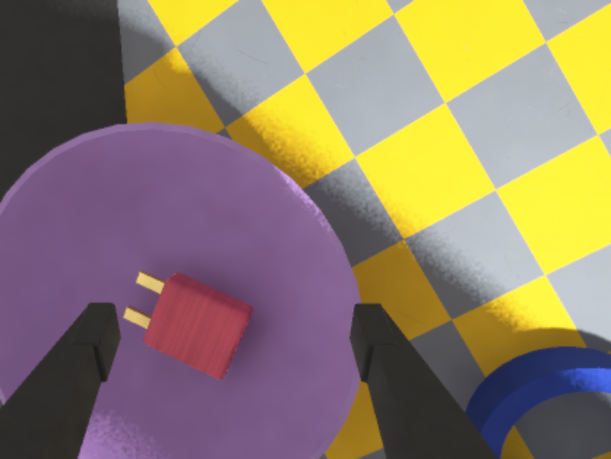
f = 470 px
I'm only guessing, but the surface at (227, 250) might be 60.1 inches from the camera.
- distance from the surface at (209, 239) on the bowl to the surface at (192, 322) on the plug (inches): 1.8
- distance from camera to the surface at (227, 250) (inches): 9.8
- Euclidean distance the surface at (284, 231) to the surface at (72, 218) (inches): 4.3
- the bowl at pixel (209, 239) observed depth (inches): 9.8
